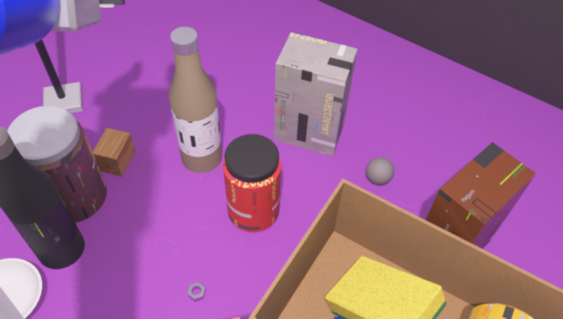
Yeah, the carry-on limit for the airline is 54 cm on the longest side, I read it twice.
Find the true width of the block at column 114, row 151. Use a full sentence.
The block at column 114, row 151 has a width of 5 cm.
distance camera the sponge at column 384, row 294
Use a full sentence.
The distance between the lens and the sponge at column 384, row 294 is 60 cm.
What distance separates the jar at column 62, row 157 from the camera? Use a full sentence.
In camera coordinates, the jar at column 62, row 157 has a depth of 65 cm.
